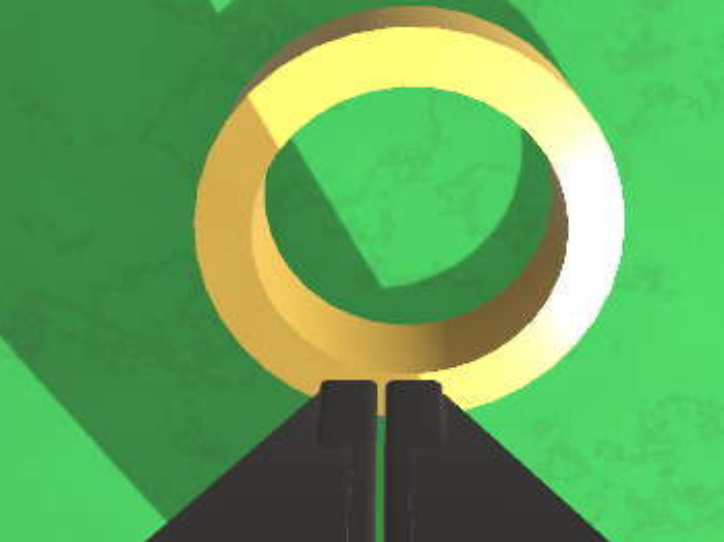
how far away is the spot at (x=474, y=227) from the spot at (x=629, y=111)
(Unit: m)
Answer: 0.051
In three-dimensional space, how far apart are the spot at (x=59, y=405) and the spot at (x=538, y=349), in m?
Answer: 0.139
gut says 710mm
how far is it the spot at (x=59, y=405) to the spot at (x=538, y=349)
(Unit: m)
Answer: 0.139
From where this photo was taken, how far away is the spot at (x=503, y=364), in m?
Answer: 0.229
